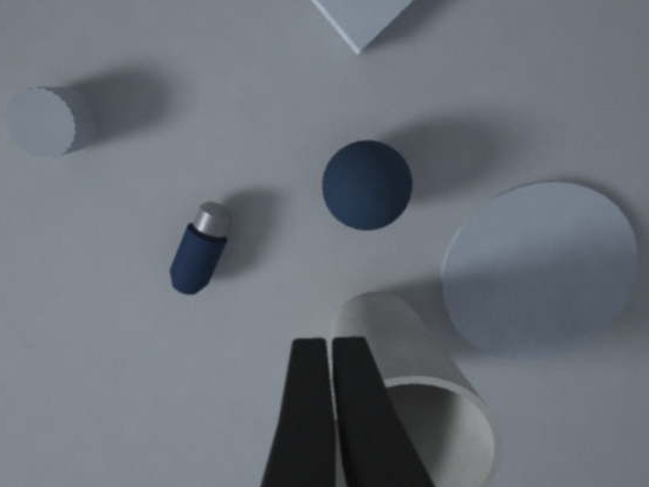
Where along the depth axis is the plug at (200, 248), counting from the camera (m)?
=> ~0.212 m
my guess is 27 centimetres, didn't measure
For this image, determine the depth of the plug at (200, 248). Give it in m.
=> ~0.212 m
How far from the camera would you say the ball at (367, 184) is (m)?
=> ~0.186 m
